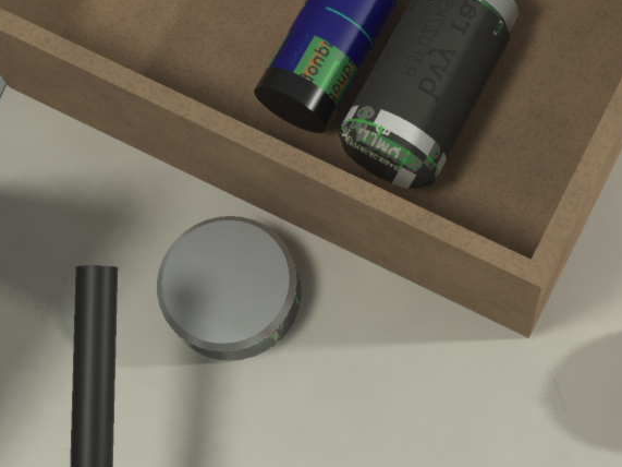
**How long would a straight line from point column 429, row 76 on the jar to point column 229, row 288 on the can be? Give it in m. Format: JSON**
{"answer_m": 0.176}

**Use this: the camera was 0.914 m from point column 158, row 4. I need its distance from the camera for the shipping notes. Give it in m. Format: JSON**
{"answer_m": 0.914}

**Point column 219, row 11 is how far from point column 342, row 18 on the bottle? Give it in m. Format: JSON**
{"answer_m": 0.105}

